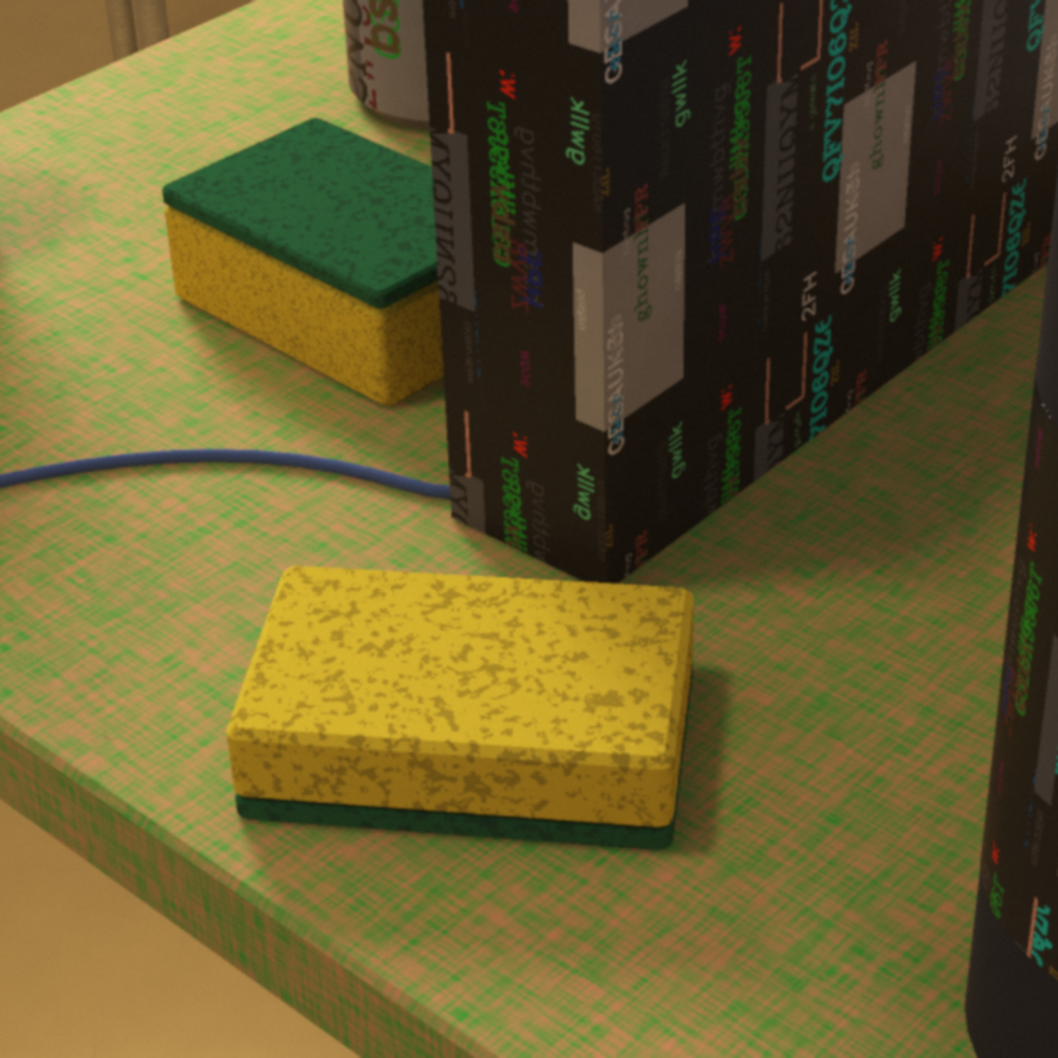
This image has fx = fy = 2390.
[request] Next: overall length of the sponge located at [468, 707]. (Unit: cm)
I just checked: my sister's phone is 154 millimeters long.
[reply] 9.9 cm
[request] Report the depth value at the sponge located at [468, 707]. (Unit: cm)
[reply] 52.7 cm
